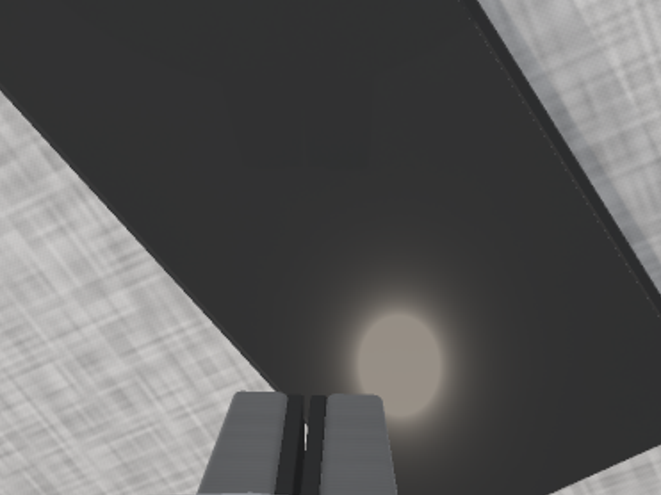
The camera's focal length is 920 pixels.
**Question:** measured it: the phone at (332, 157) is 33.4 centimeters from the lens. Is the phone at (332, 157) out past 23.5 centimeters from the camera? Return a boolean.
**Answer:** True

